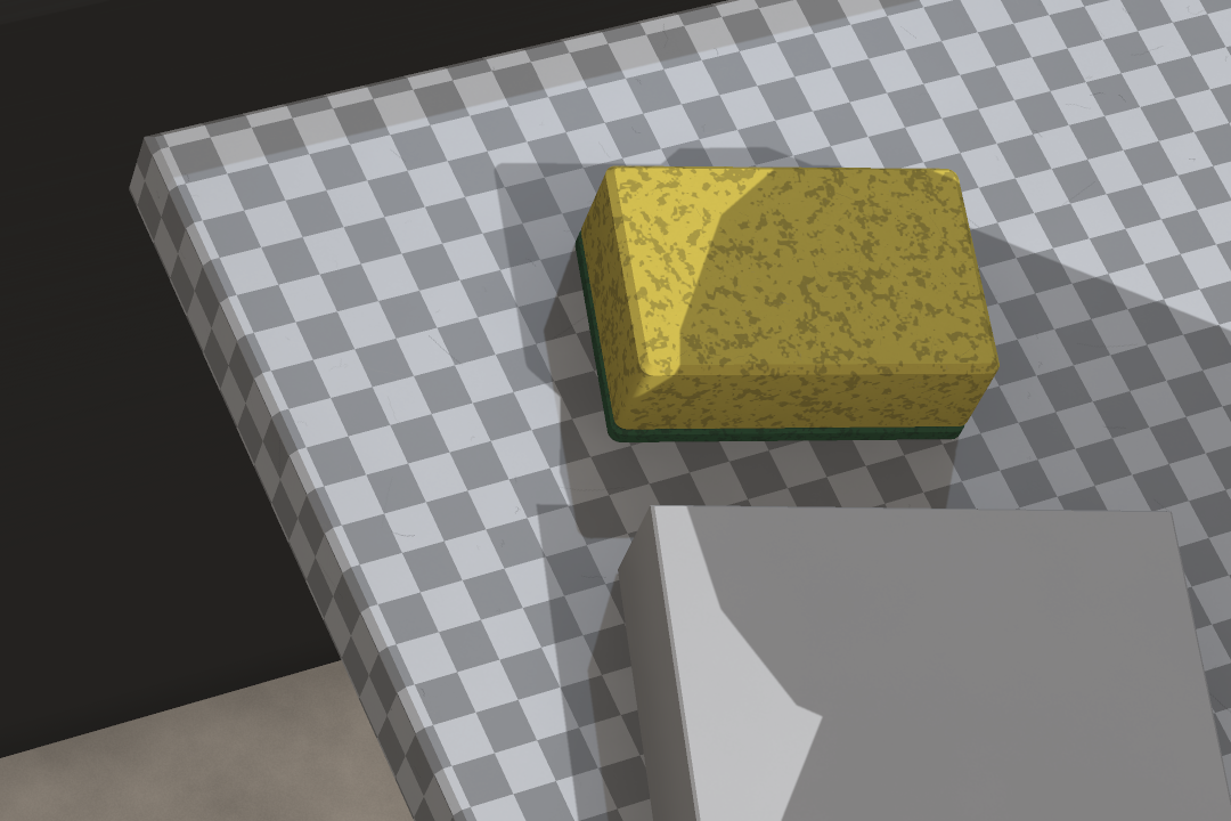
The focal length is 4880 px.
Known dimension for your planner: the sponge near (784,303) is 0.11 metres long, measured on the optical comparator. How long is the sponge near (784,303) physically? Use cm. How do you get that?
Physical span ≈ 11.0 cm (from the question)
No estimate is needed, so the answer is 11.0 cm.
